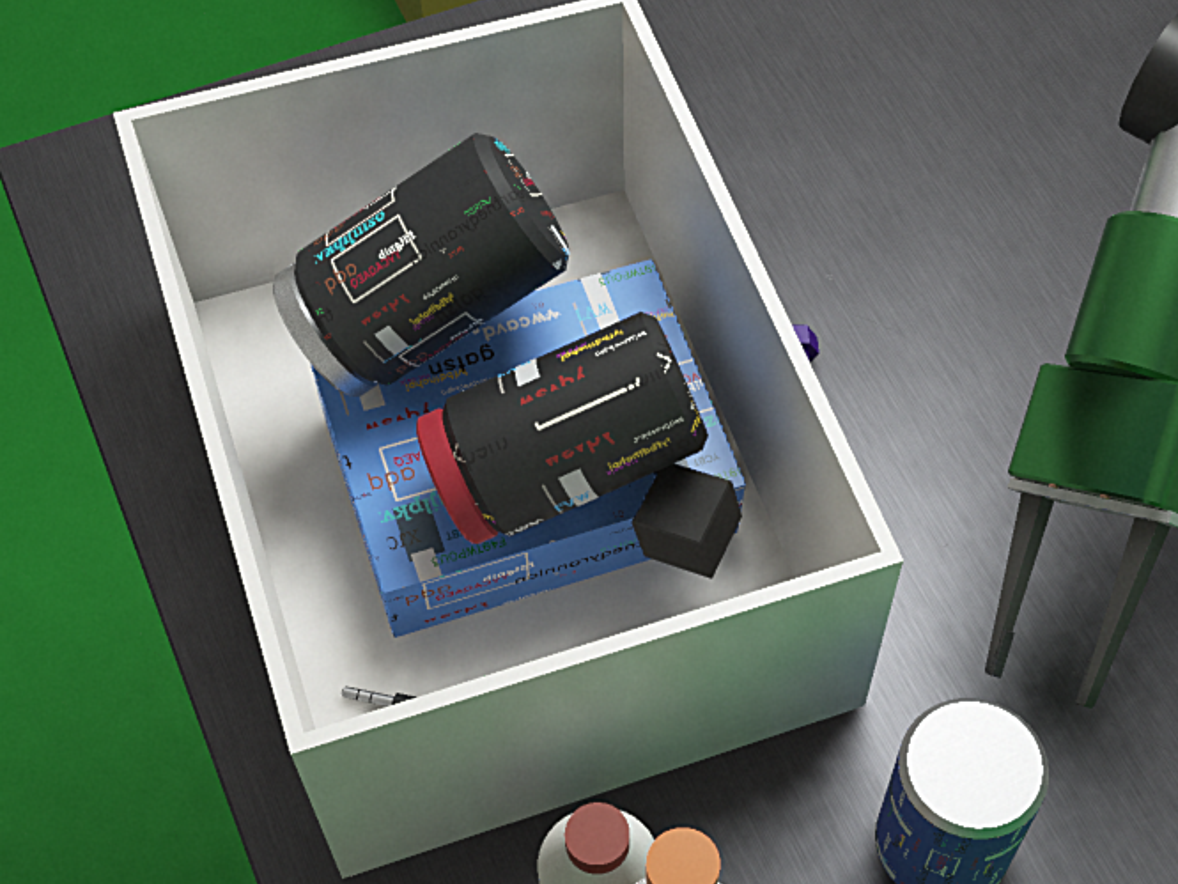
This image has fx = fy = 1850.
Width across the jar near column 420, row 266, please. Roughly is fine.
~8 centimetres
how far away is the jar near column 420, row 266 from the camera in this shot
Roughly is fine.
~96 centimetres
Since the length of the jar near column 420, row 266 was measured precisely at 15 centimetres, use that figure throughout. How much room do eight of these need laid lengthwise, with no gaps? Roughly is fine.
120 centimetres
